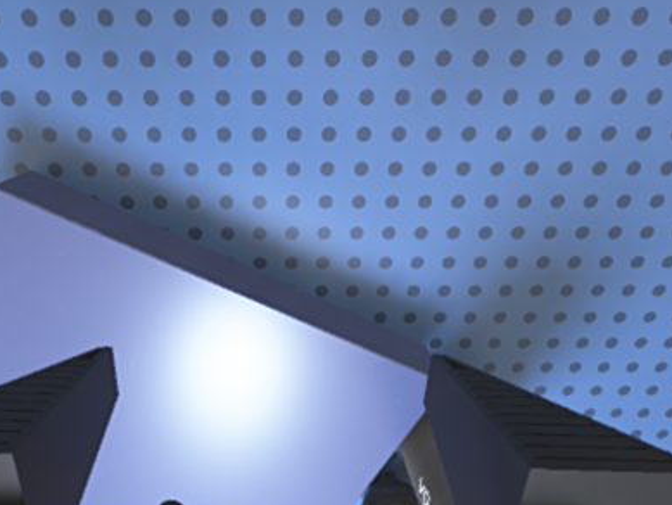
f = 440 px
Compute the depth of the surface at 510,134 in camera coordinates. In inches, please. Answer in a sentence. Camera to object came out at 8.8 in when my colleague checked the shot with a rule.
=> No need to estimate: it's 8.8 in.
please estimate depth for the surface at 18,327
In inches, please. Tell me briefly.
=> 7.3 in.
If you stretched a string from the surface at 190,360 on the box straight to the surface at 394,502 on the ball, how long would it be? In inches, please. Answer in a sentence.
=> I get 6 in.
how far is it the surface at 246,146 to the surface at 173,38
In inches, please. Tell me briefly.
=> Straight line: 2.2 in.
